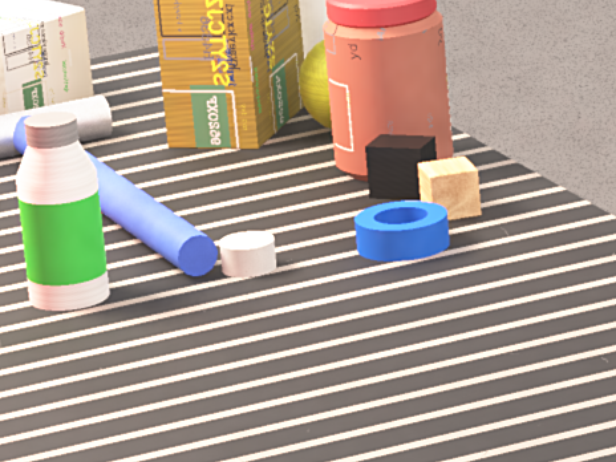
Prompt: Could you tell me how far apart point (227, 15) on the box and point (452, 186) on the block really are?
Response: 0.23 m

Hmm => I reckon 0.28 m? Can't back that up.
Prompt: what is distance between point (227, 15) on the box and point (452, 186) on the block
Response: 0.23 m

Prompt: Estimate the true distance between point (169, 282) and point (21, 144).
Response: 0.27 m

